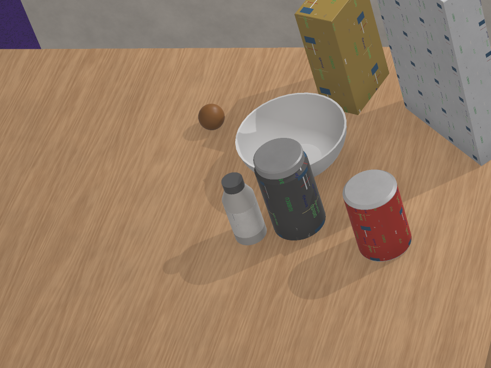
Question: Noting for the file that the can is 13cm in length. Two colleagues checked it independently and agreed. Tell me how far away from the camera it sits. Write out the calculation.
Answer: Actual size ≈ 13.0 cm (as stated)
Opposite edges: (364, 170), (389, 259)
Size in pixels = sqrt((389 - 364)^2 + (259 - 170)^2) = 92 px
Focal length ≈ 1920 px
Depth = focal length * actual size / size in pixels = 1920 * 13.0 / 92 = 271.3 cm
